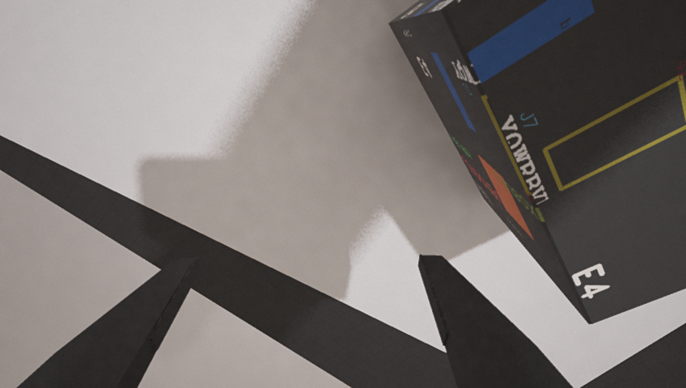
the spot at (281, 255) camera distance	19.9 cm
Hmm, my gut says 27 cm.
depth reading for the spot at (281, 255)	19.9 cm
